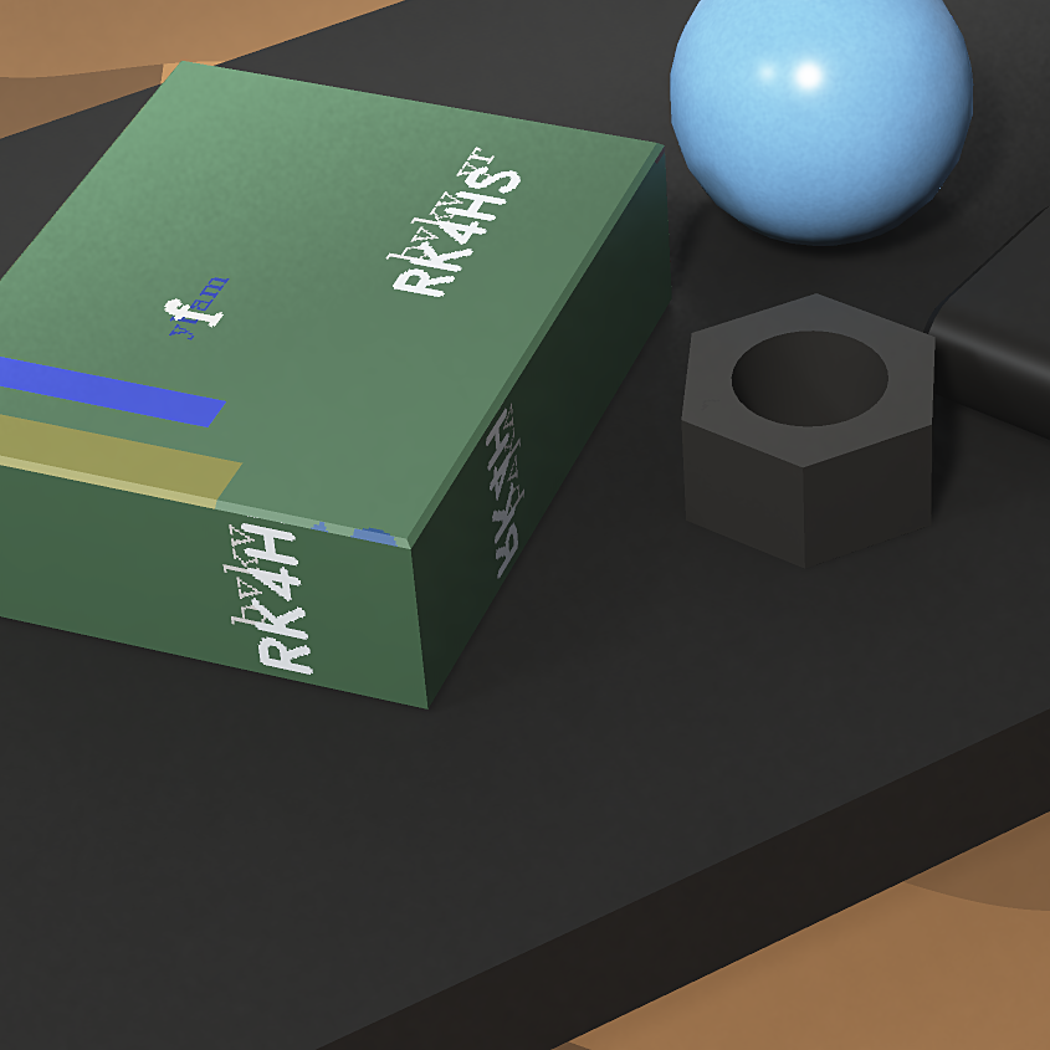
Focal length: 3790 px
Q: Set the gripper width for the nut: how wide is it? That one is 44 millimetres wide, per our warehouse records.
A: 44 millimetres
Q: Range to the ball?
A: About 705 millimetres
